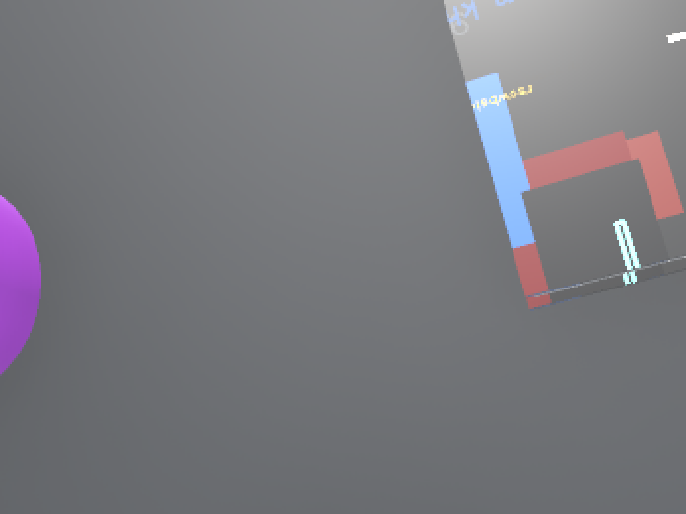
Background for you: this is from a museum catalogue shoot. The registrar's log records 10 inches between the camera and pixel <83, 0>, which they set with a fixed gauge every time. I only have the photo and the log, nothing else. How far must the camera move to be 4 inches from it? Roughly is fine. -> It works out to 6 inches.
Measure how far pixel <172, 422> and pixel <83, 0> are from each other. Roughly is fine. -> 4 inches
